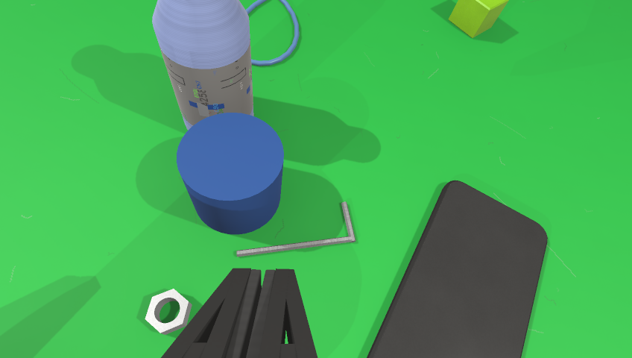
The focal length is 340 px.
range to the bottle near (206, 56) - 18 cm
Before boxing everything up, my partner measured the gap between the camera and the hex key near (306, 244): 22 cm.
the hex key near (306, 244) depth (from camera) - 22 cm
